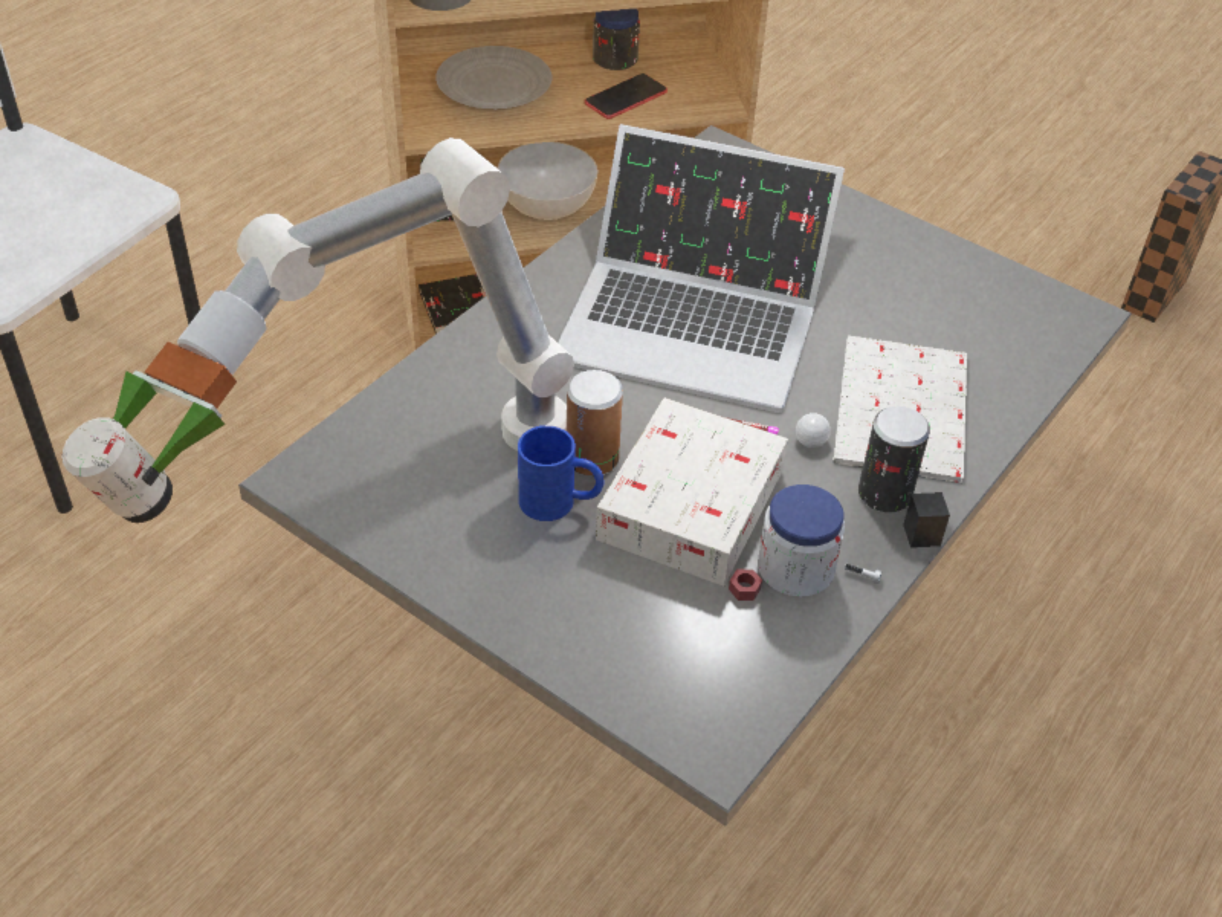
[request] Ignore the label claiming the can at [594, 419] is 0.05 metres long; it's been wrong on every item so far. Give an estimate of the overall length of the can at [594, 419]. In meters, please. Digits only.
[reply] 0.11
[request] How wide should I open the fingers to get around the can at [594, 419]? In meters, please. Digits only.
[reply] 0.06
